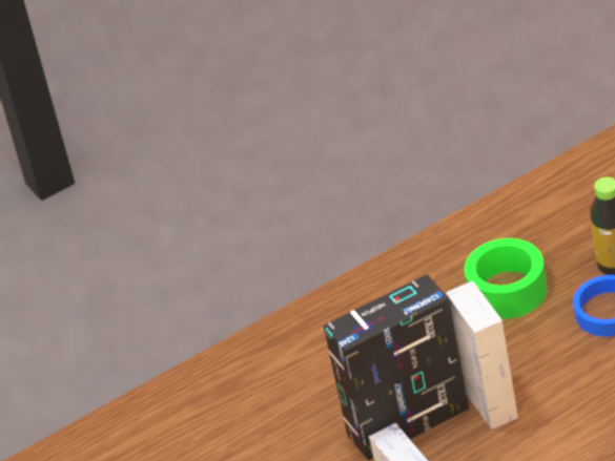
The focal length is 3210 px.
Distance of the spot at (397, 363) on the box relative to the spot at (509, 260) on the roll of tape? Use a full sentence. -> Taking depth into account, the spot at (509, 260) on the roll of tape and the spot at (397, 363) on the box are 0.34 meters apart.
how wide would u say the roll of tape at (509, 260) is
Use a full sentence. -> The width of the roll of tape at (509, 260) is 0.11 meters.
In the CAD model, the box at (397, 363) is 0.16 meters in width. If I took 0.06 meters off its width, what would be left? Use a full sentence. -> That would be 0.1 meters.
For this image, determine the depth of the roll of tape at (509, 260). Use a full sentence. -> Relative to the camera, the roll of tape at (509, 260) sits at a depth of 4.18 meters.
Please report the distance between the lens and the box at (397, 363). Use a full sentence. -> The camera is separated from the box at (397, 363) by 3.9 meters.
